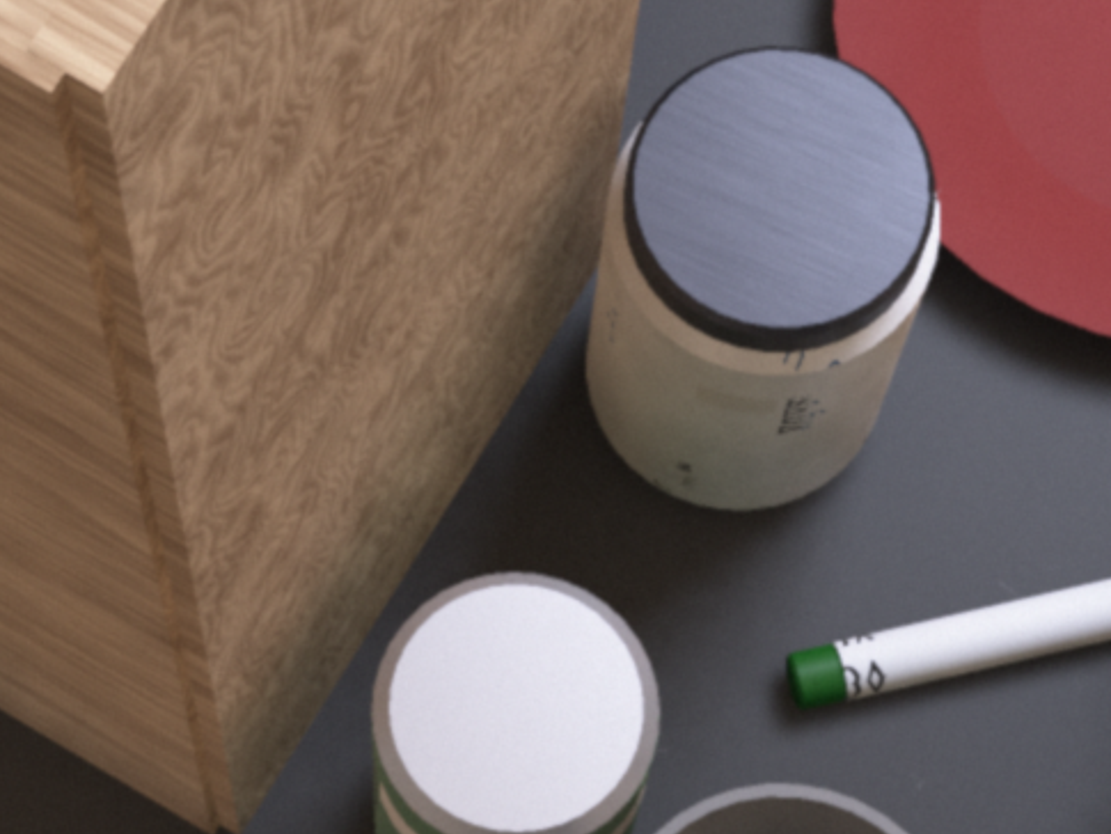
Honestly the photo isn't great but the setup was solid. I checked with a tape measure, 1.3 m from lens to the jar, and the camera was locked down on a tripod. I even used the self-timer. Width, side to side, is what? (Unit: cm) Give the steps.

Depth ≈ 130.0 cm, as given
Opposite edges: (606, 220), (906, 333)
Size in pixels = √((906 − 606)² + (333 − 220)²) = 321 px
Focal length ≈ 4040 px
Actual size = depth × size in pixels / focal length = 130.0 × 321 / 4040 = 10.3 cm
